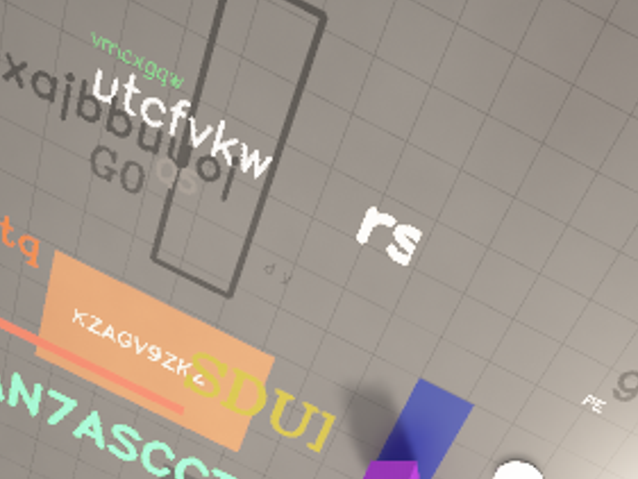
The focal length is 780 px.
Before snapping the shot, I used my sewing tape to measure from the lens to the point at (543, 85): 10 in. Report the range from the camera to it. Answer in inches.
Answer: 10 in
